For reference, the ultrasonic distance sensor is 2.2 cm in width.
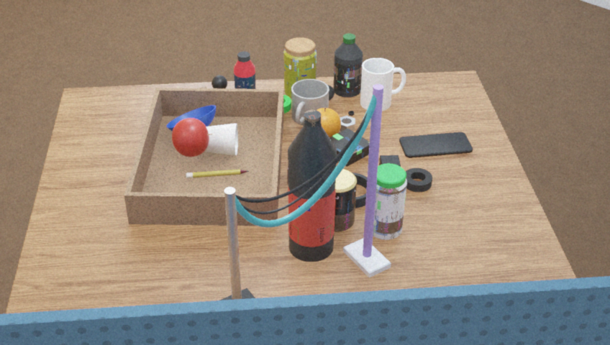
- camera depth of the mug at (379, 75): 196.3 cm
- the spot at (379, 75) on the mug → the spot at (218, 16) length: 199.2 cm
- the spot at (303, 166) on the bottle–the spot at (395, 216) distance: 25 cm
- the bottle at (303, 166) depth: 147.1 cm
